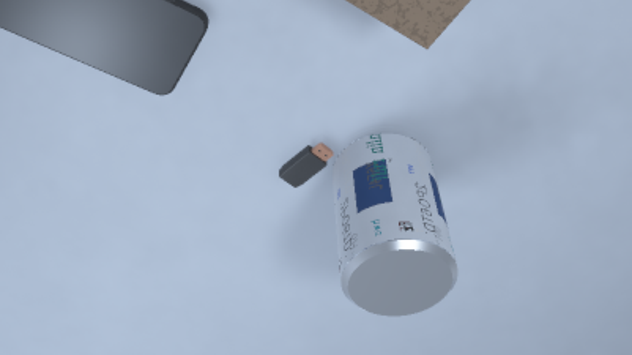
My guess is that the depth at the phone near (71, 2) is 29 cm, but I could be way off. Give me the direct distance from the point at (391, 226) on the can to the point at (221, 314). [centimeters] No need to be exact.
Around 26 cm.
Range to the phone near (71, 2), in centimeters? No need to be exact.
Around 40 cm.
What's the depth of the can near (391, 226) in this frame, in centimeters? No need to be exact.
Around 42 cm.
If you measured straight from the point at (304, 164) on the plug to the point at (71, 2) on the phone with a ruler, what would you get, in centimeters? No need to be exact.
Around 19 cm.
